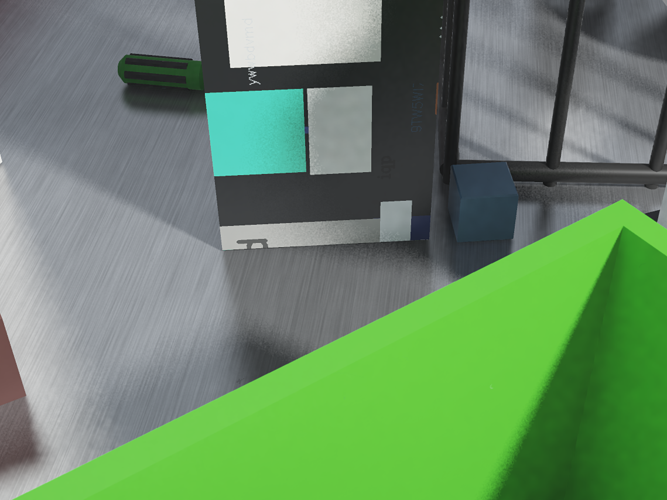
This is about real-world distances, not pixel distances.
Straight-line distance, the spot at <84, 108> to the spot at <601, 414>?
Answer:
Looks like 332 millimeters.
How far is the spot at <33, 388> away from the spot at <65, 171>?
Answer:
~138 millimeters
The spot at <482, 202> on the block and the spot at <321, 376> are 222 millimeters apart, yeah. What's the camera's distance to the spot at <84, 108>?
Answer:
527 millimeters from the camera.
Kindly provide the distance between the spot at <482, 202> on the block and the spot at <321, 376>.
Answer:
I get 222 millimeters.
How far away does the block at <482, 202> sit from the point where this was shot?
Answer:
427 millimeters from the camera.
